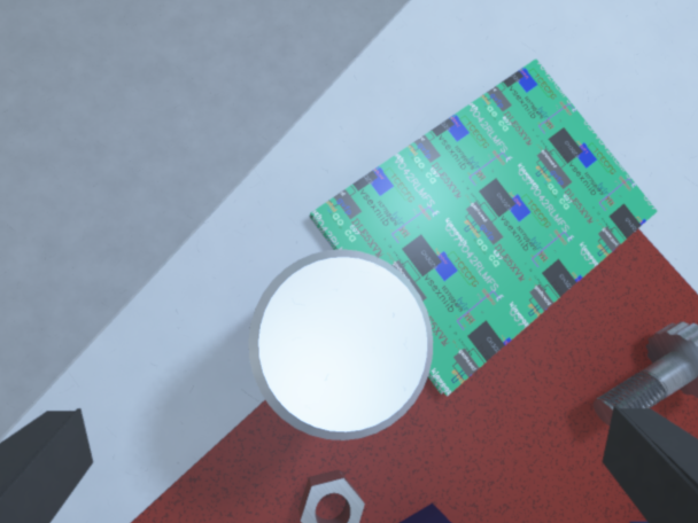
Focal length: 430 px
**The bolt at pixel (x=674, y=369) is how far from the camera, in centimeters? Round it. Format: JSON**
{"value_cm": 28}

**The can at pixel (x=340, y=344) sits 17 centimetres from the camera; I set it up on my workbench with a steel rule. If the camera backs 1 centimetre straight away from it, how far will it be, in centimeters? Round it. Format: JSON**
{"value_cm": 18}

